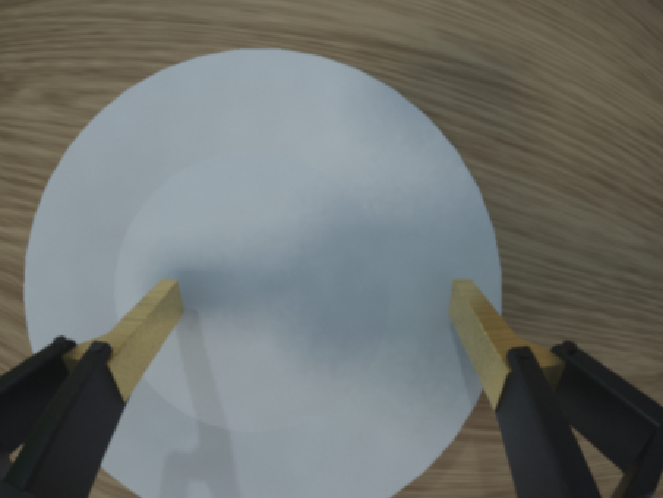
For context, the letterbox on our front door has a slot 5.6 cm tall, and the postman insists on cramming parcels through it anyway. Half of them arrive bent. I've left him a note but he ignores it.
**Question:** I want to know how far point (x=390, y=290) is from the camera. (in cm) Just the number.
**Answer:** 14.4

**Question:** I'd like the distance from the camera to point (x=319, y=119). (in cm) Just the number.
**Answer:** 14.2

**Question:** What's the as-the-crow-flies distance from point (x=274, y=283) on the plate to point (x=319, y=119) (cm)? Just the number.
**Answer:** 6.9

